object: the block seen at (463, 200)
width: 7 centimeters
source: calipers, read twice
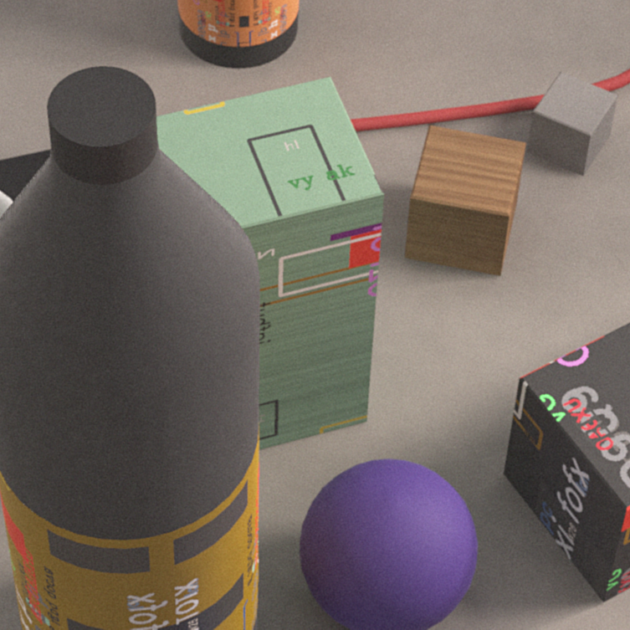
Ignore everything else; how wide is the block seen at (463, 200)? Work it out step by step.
True size ≈ 7.0 cm (your figure)
There's nothing to calculate: the width is 7.0 cm.
